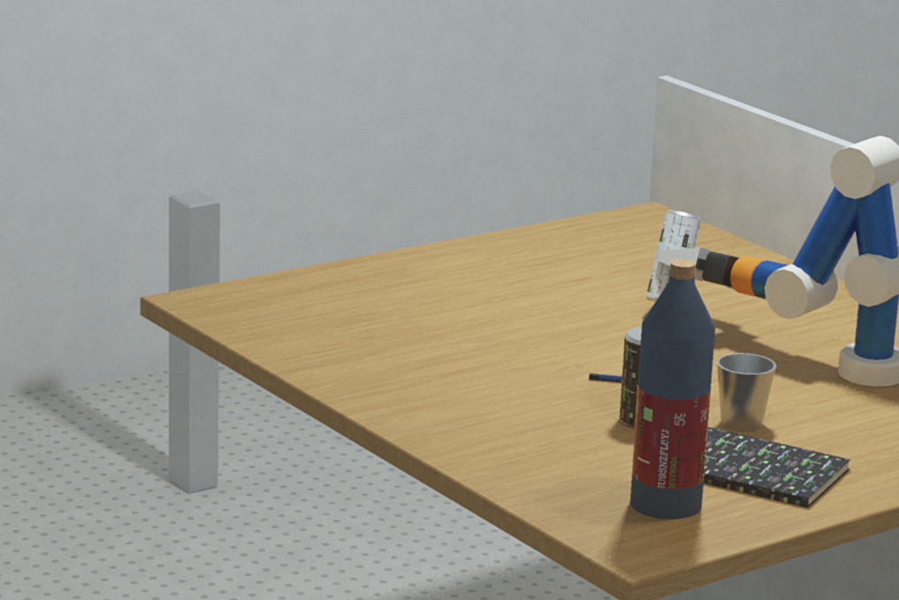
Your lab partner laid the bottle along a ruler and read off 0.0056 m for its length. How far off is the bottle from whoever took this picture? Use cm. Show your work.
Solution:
0.0056 m can't be right, so I'll go by the picture.
Physical span: about 32.0 cm
Opposite edges: (664, 519), (683, 258)
Apparent span = sqrt((683 - 664)^2 + (519 - 258)^2) = 262 px
Focal length: about 2750 px
Depth = focal length * physical span / apparent span = 2750 * 32.0 / 262 = 335.9 cm
